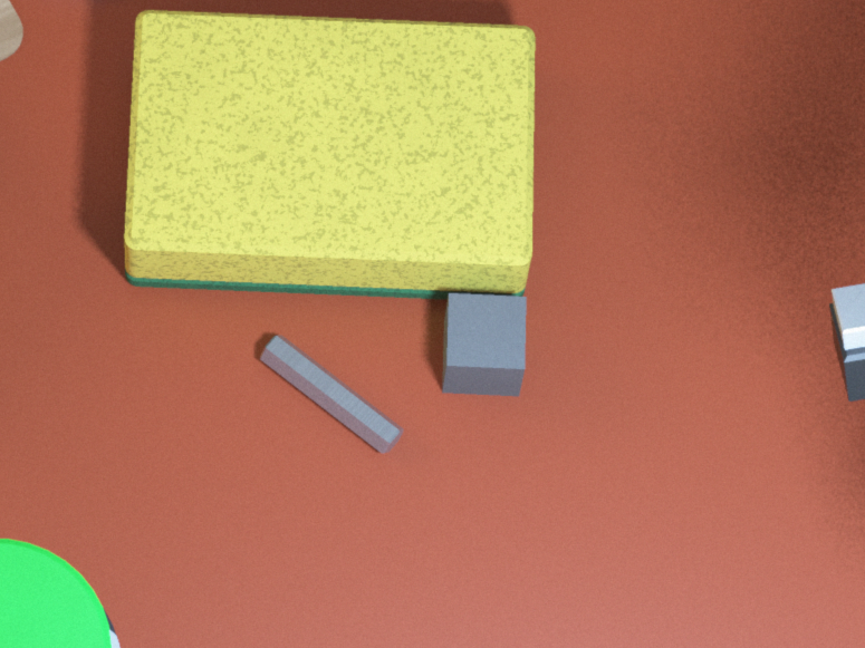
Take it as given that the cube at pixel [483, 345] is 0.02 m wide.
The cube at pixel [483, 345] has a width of 0.02 m.
